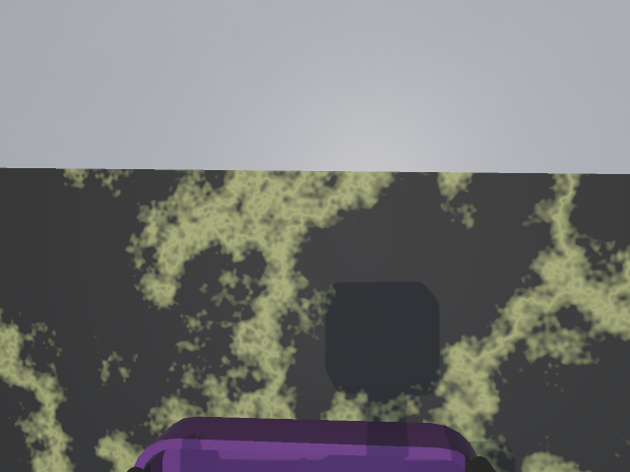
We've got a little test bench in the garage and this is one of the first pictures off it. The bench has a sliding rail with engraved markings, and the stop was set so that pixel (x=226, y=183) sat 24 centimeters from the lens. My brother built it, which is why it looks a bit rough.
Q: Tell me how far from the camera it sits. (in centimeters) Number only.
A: 24
